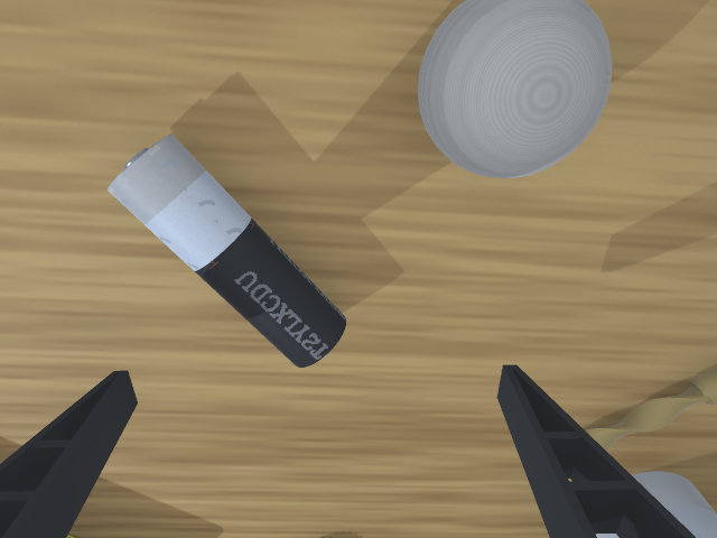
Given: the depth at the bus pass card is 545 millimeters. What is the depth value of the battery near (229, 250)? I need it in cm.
around 11.6 cm
